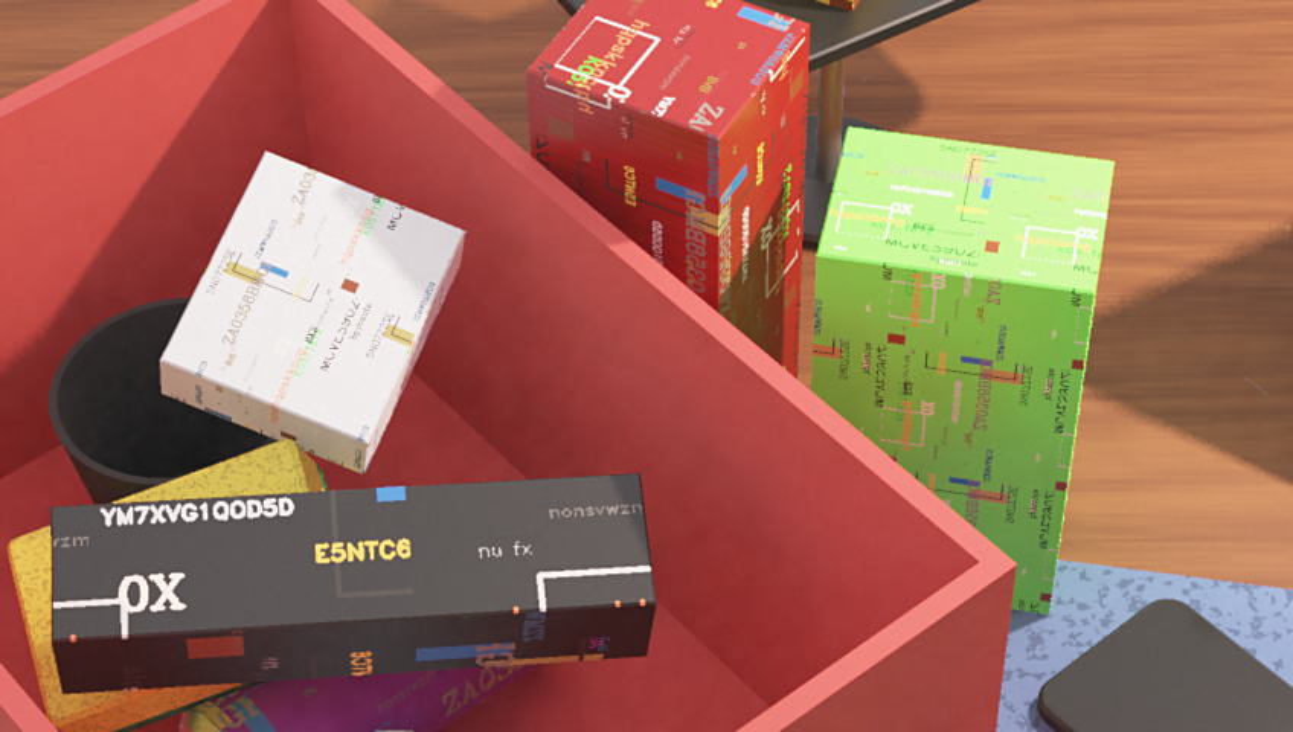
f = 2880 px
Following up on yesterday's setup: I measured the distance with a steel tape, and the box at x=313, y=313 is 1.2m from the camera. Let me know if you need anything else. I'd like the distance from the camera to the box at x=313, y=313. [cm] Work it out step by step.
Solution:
Distance = 120.0 cm (from the question)
No estimate is needed, so the answer is 120.0 cm.
